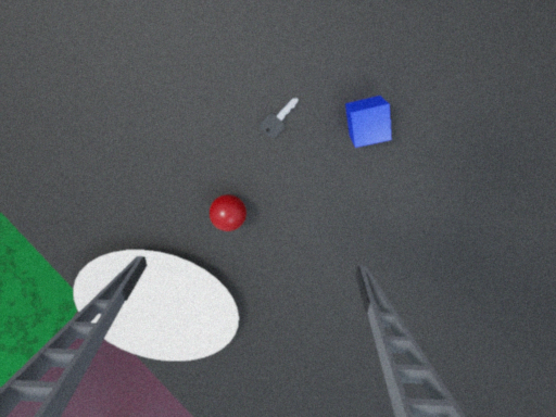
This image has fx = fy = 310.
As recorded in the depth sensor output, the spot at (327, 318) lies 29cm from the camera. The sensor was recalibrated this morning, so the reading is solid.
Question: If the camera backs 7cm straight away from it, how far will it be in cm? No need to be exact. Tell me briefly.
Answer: That comes to 36cm.

